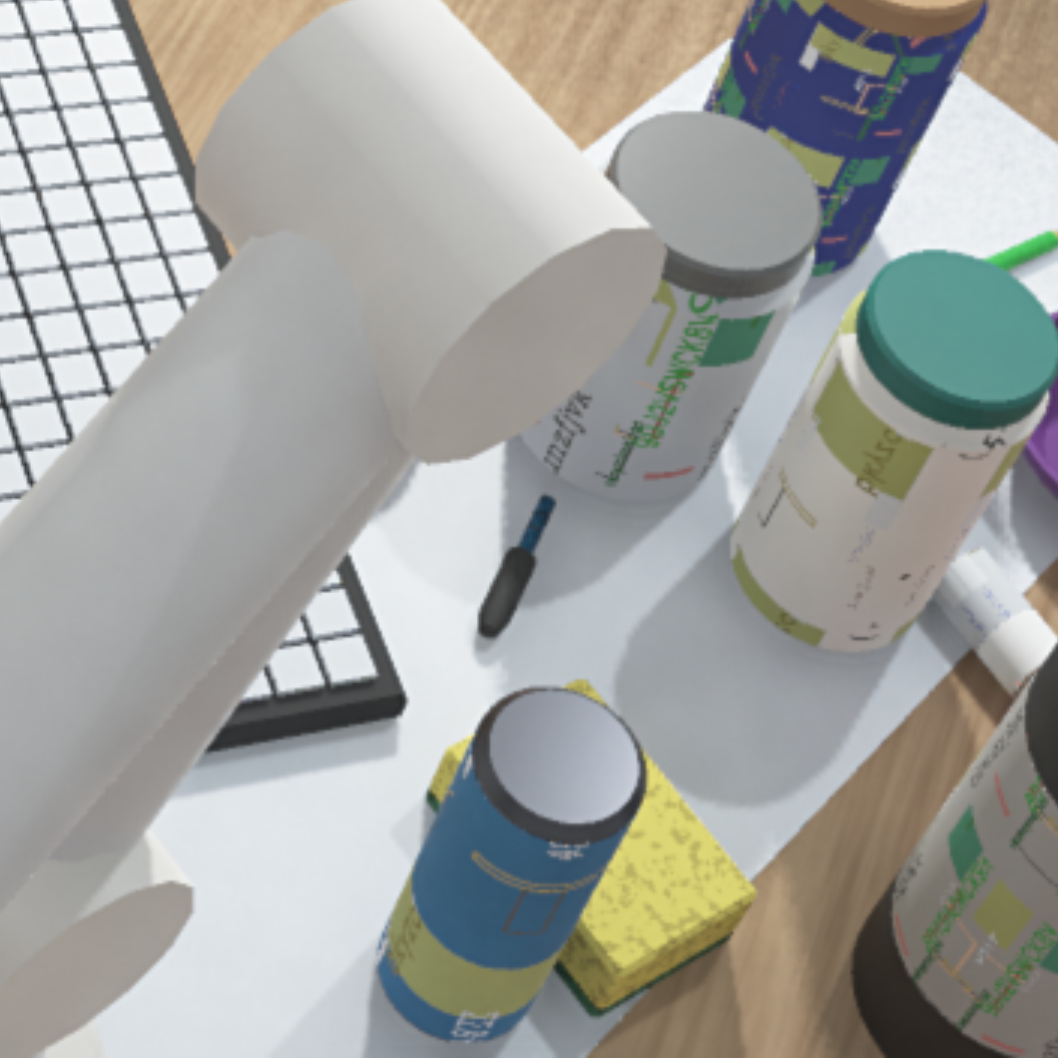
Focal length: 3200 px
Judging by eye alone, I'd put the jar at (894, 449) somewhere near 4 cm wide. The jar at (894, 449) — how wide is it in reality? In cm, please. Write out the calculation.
Distance from the camera ~ 108.5 cm
Opposite edges: (801, 401), (990, 501)
Size in the image = sqrt((990 - 801)**2 + (501 - 401)**2) = 214 px
Actual size = distance from the camera * size in the image / focal length = 108.5 * 214 / 3200 = 7.3 cm
